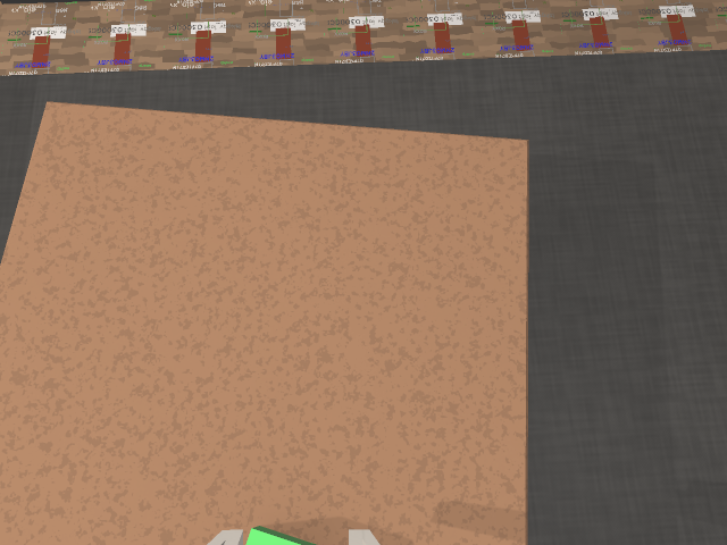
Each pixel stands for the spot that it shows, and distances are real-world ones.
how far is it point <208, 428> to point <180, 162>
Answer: Around 8.1 centimeters
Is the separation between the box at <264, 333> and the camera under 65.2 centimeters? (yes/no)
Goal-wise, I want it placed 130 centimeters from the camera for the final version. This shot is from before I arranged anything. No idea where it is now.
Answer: Yes
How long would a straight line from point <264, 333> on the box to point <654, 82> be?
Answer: Around 18.3 centimeters
